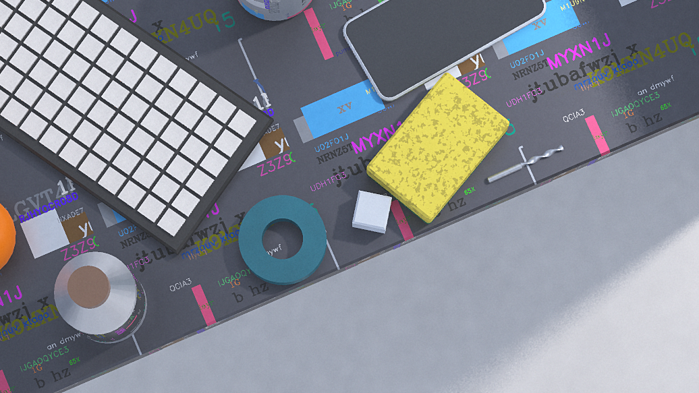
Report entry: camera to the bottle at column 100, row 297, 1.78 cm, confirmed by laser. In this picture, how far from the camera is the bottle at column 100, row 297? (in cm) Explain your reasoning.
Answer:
1.78 cm can't be right, so I'll go by the picture.
Real size ≈ 5.8 cm
Edges: (72, 326), (128, 269)
Size in the image = √((128 - 72)² + (326 - 269)²) = 80 px
Focal length ≈ 2420 px
Distance = focal length · real size / size in the image = 2420 · 5.8 / 80 = 175.4 cm
